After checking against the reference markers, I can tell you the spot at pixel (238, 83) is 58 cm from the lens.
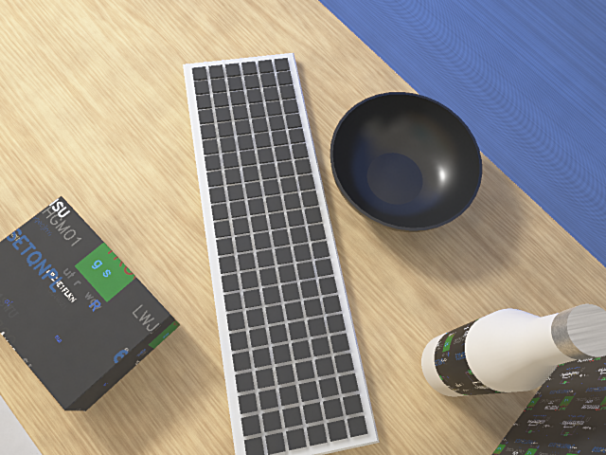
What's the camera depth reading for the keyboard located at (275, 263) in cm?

approx. 51.5 centimetres

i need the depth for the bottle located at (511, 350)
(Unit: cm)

approx. 34.8 centimetres

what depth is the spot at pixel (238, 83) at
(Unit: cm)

58 centimetres

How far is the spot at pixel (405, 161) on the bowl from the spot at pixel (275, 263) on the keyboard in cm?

approx. 19.2 centimetres

